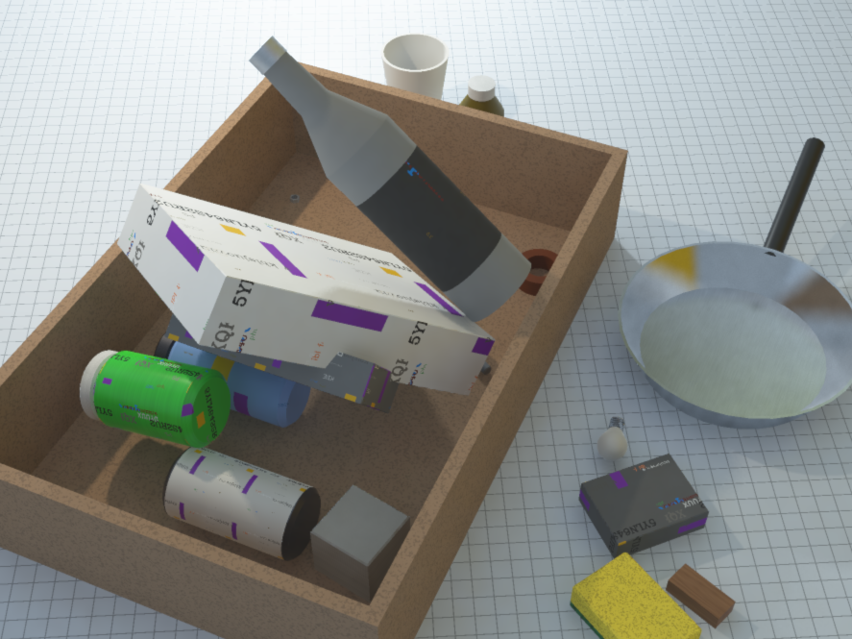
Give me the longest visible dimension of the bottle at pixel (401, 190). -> 0.301 metres
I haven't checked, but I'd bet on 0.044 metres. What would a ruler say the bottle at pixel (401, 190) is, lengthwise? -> 0.301 metres
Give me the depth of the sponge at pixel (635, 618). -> 0.975 metres
